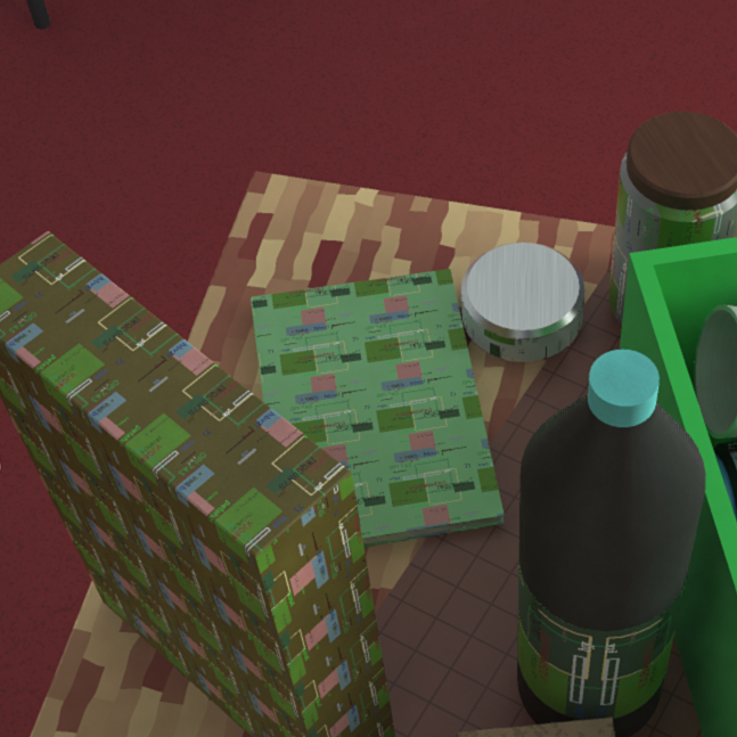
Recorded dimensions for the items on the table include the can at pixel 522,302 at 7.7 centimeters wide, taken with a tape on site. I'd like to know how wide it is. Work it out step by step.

True size: about 7.7 cm (as stated)
So the width is 7.7 cm.
